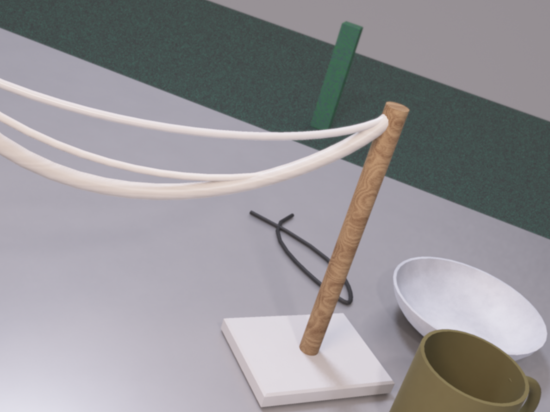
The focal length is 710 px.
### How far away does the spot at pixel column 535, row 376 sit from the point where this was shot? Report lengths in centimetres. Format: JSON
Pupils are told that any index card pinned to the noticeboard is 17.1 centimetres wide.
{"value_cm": 72.1}

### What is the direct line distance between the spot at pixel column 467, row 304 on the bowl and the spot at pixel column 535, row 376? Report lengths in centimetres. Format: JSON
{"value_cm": 10.9}

